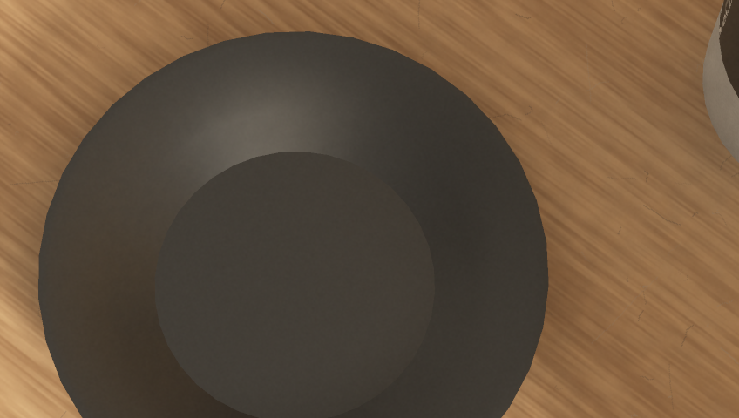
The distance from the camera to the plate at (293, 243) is 786 mm.
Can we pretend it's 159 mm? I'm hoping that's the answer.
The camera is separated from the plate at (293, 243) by 786 mm.
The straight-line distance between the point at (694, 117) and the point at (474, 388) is 113 mm.
